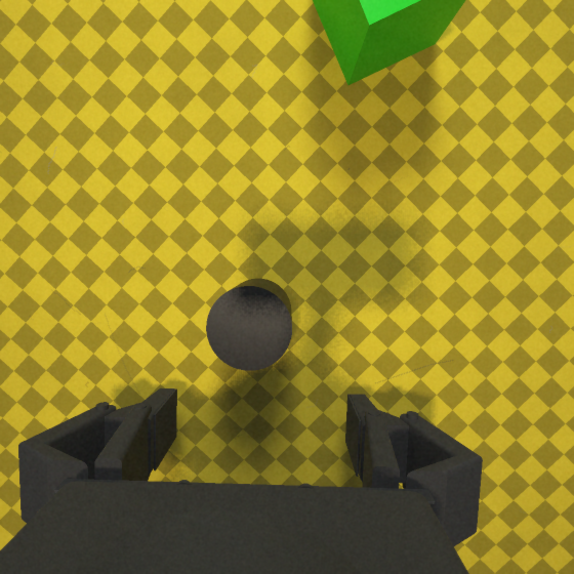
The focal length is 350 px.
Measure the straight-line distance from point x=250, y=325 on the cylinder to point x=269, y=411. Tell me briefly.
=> The straight-line distance between point x=250, y=325 on the cylinder and point x=269, y=411 is 2.7 inches.
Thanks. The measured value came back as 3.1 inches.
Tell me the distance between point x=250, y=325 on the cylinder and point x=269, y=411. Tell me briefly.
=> Going straight from point x=250, y=325 on the cylinder to point x=269, y=411 covers 3.1 inches.
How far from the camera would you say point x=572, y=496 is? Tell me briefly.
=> Measured from the camera, point x=572, y=496 is 8.4 inches away.
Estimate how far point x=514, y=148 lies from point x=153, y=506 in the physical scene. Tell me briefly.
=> The Euclidean distance from point x=153, y=506 to point x=514, y=148 measures 9.3 inches.
